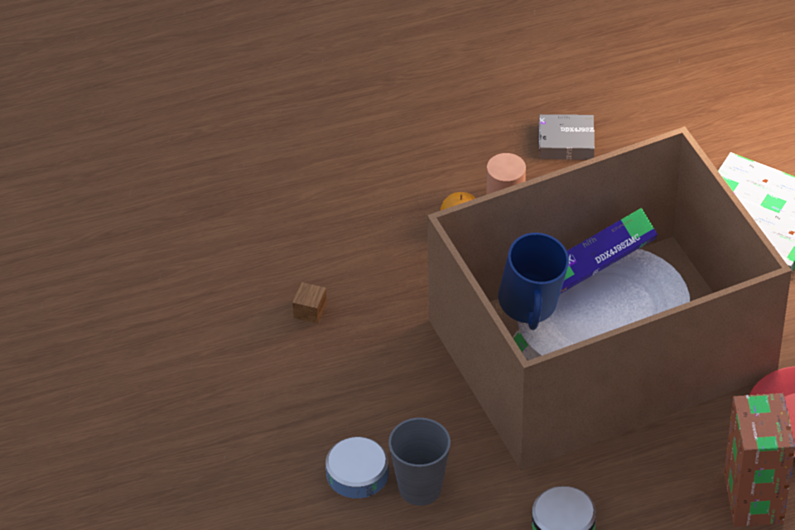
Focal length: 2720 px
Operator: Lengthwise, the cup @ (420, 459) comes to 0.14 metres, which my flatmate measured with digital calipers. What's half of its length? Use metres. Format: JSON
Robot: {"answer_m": 0.07}
